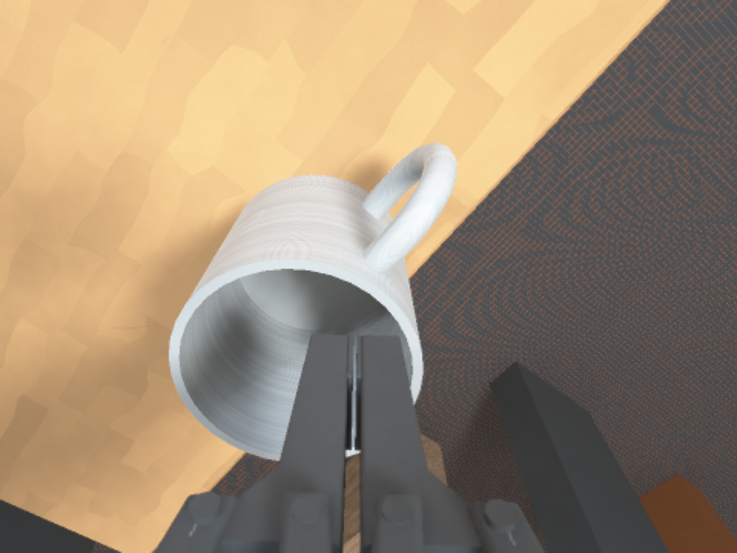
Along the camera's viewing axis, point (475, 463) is 1599 millimeters out.
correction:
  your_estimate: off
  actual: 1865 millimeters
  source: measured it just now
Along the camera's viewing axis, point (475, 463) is 1865 millimeters out.
